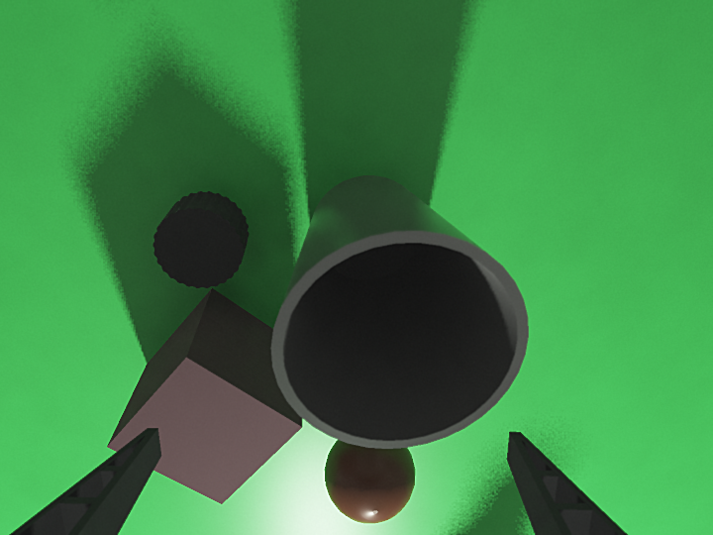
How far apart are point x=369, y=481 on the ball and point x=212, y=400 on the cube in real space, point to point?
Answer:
I'd say 8.3 cm.
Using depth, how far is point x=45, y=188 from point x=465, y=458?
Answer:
Around 23.3 cm.
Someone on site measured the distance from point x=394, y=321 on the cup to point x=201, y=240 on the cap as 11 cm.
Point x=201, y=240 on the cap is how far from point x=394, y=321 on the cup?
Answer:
Using the given value, 11 cm.
